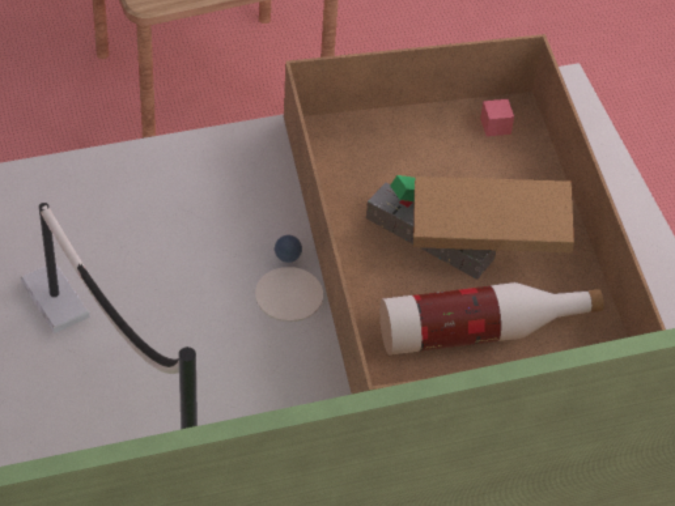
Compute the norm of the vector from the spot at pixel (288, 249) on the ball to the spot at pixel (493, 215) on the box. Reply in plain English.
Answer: Roughly 0.29 m in a straight line.
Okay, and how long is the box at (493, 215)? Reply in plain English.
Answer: Somewhere around 0.22 m.
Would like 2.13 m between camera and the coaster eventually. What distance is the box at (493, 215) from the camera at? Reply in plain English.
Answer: It's 2.31 m away.
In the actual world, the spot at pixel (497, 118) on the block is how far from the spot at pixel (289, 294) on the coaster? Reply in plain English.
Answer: About 0.45 m.
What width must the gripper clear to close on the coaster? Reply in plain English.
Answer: Probably around 0.09 m.
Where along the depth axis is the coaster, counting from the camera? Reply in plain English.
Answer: Its depth is about 2.34 m.
